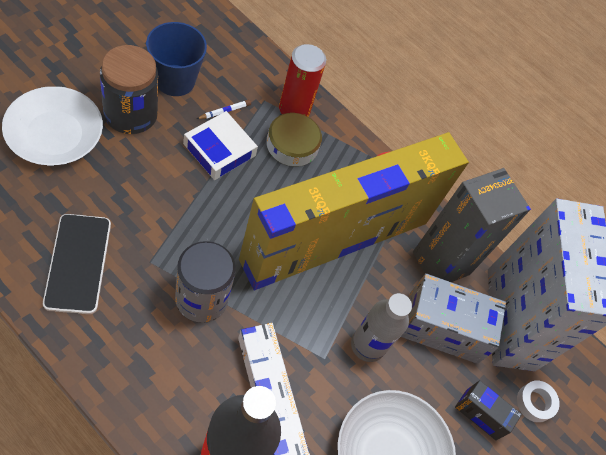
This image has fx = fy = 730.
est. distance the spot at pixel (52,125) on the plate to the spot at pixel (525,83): 158.9 centimetres
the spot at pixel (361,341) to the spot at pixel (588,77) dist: 168 centimetres
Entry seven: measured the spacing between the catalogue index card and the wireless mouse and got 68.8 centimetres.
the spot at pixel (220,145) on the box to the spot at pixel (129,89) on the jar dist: 16.1 centimetres
